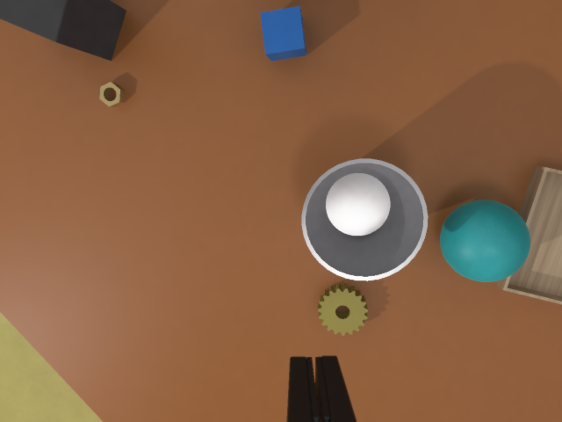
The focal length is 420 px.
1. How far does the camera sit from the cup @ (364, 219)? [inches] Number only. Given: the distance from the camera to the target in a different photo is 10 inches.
15.2
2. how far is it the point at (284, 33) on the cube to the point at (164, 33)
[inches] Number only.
4.6
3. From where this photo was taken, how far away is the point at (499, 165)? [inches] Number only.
14.4
